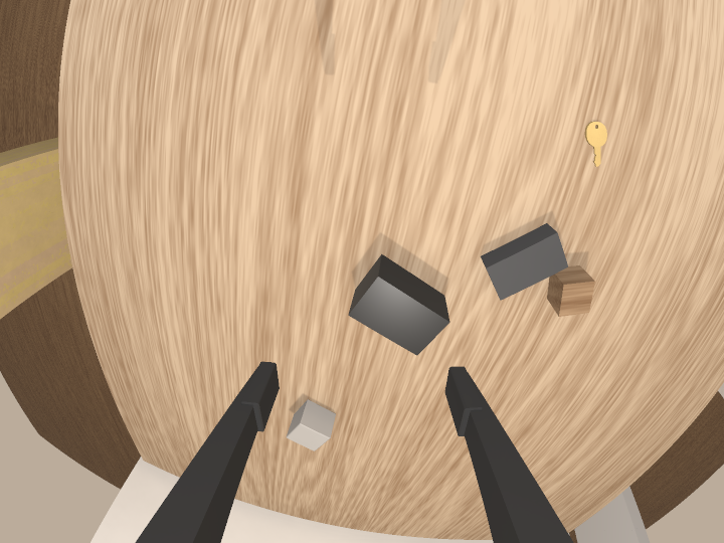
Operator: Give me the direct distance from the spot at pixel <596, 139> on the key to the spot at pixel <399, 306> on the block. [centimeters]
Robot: 24.2
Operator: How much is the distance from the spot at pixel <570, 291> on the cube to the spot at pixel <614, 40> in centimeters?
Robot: 24.7
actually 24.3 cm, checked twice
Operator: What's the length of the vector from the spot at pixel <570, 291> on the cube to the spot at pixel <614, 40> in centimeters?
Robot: 24.3
